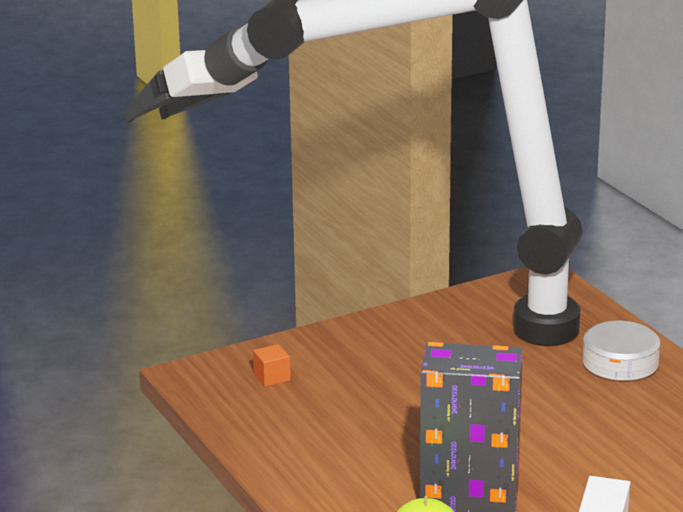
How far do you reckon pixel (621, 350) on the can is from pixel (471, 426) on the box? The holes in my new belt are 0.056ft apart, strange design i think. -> Roughly 1.1ft
